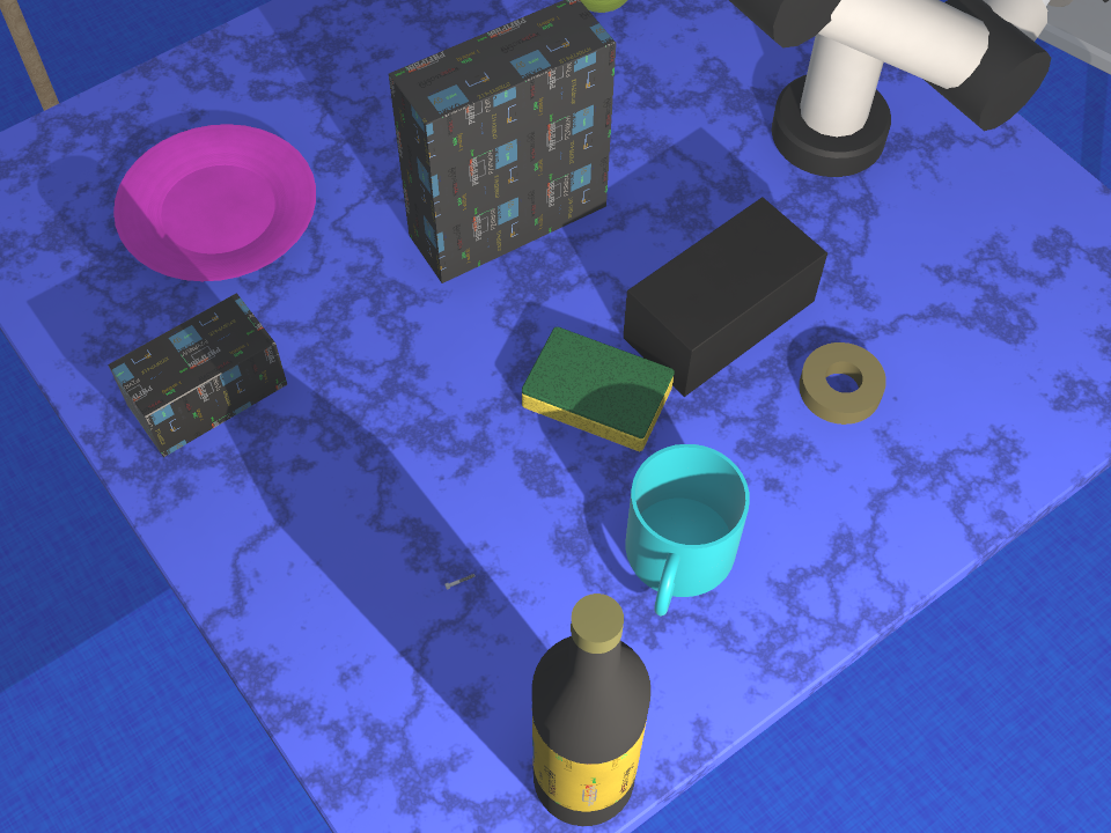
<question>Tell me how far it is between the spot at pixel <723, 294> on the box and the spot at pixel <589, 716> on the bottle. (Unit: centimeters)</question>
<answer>45.5 cm.</answer>
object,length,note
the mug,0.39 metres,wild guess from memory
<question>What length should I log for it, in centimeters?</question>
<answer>12.2 cm.</answer>
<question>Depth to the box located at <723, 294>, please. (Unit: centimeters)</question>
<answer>121 cm.</answer>
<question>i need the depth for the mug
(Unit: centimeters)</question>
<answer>118.1 cm.</answer>
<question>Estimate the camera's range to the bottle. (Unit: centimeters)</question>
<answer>87.8 cm.</answer>
